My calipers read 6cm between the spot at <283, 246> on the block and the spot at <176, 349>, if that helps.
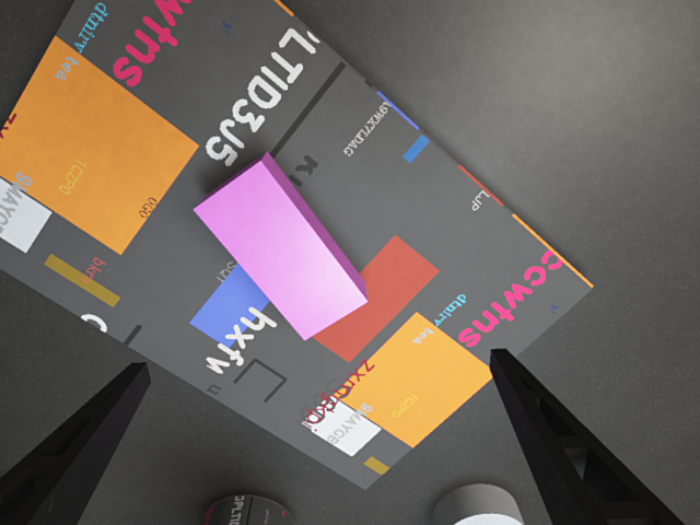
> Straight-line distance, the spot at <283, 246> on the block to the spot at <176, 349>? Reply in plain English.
It comes to 6cm.
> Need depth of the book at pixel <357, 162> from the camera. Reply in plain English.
14.5cm from the camera.
